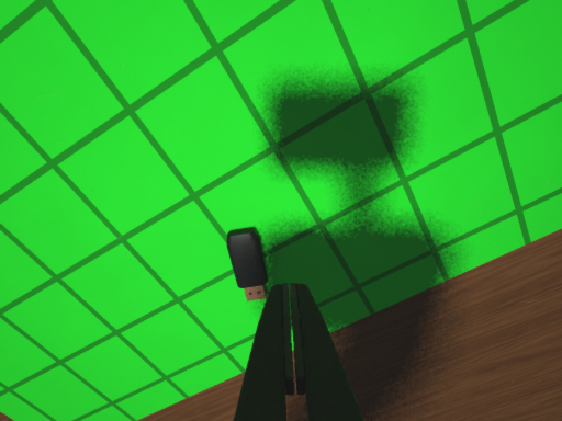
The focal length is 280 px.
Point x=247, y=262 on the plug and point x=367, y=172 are 84 mm apart.
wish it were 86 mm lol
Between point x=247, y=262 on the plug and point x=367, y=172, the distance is 84 mm.
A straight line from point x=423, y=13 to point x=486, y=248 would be 138 mm long.
